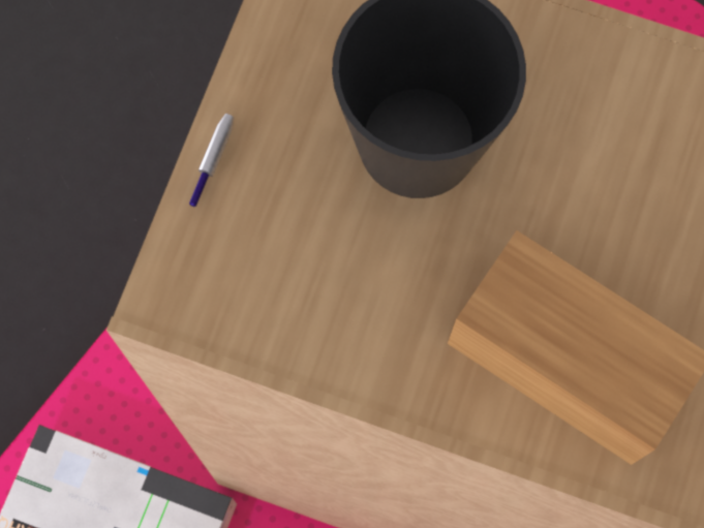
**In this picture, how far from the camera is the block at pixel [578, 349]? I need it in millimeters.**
620mm

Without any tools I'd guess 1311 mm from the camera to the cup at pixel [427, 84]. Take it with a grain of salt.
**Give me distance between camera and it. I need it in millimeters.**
700mm

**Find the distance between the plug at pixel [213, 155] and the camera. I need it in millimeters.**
690mm

